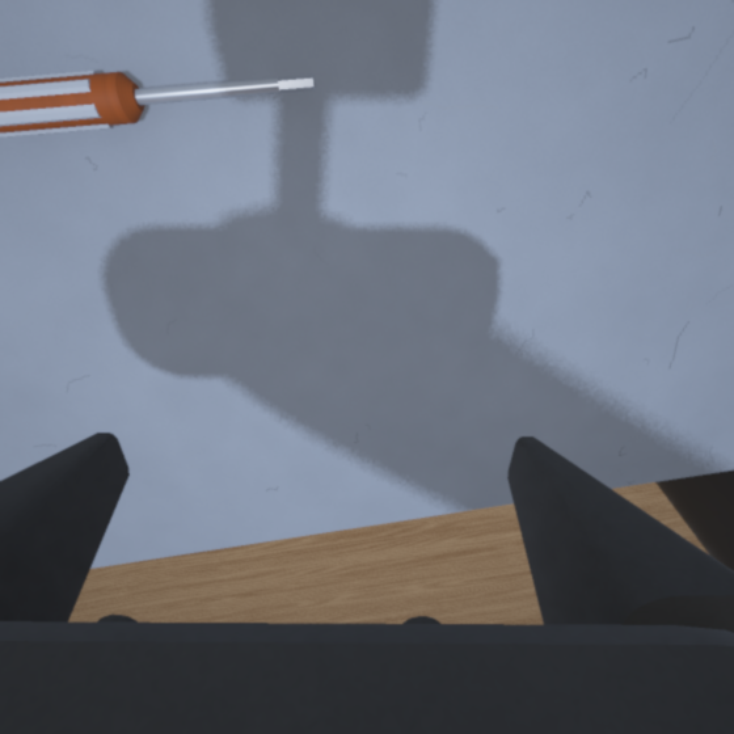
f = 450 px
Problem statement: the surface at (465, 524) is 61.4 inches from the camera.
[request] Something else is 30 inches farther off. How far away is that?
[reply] 91.4 inches
